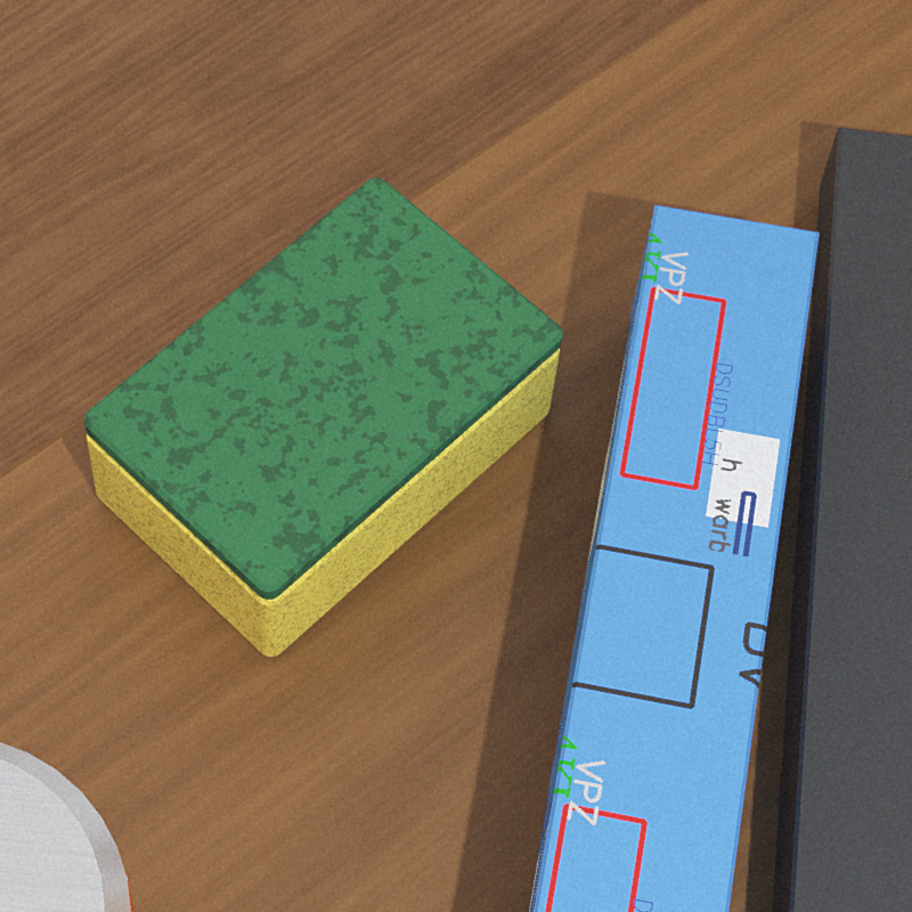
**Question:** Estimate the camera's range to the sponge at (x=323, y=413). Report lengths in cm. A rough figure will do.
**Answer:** 53 cm

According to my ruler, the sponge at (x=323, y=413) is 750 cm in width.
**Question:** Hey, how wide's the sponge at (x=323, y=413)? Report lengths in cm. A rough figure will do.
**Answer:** Roughly 7 cm. The 750 cm figure must have the wrong number or unit.

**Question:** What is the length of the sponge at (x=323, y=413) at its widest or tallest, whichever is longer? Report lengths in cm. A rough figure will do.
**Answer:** 10 cm

